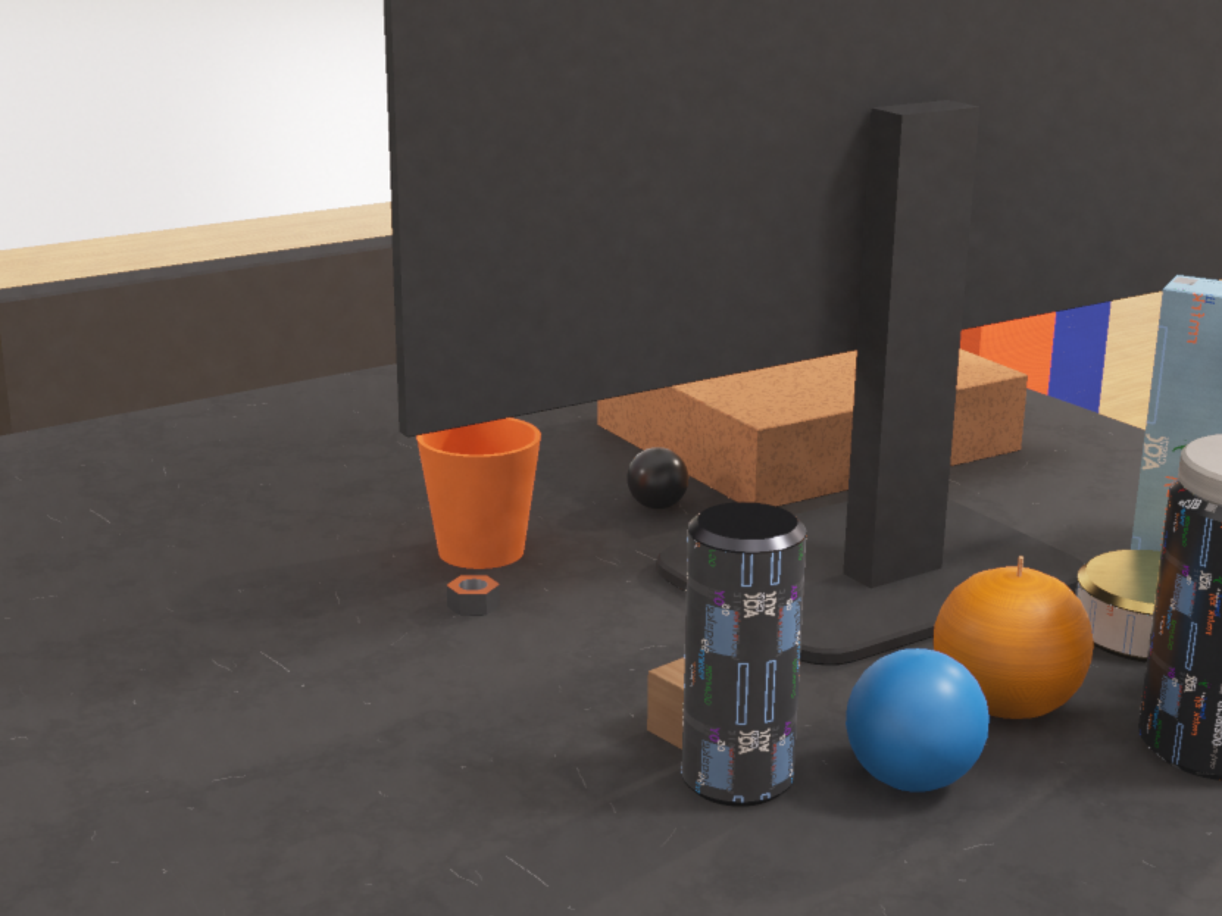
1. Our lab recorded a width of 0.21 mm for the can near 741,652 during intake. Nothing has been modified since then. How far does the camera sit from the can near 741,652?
826 mm
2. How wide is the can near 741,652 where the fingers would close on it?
About 51 mm, going by the photo. Is 0.21 mm a typo?
